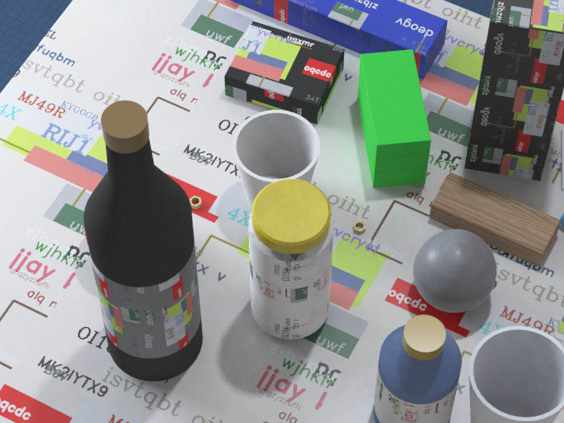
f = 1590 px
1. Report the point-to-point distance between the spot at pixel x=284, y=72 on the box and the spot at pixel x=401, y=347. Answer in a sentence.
The spot at pixel x=284, y=72 on the box and the spot at pixel x=401, y=347 are 33.4 cm apart.
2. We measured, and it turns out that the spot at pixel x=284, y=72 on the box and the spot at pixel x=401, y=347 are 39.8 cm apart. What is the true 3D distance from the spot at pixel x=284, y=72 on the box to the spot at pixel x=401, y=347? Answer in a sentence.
The distance from the spot at pixel x=284, y=72 on the box to the spot at pixel x=401, y=347 is 39.8 cm.
